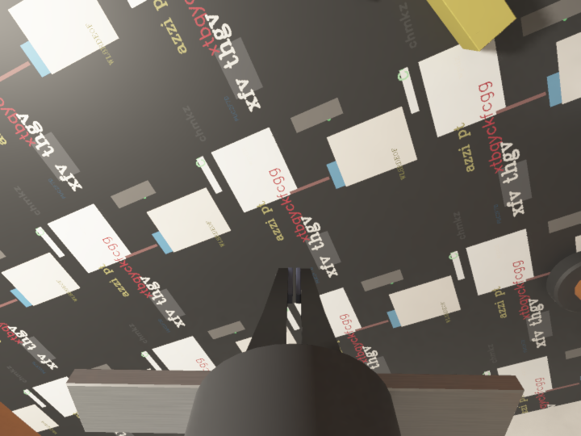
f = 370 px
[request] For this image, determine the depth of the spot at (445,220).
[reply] roughly 45.7 centimeters
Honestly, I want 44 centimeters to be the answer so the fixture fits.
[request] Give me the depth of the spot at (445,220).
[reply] roughly 45.7 centimeters
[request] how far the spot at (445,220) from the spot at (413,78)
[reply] roughly 17.8 centimeters
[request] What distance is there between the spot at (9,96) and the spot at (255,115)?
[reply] roughly 26.6 centimeters
